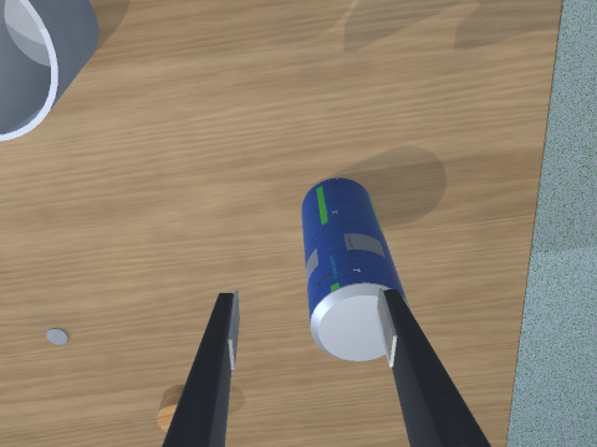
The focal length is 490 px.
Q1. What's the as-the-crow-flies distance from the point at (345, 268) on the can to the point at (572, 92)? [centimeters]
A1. 115

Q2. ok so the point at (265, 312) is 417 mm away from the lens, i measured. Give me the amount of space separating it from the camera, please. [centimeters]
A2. 41.7

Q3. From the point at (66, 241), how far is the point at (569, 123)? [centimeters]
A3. 120.5

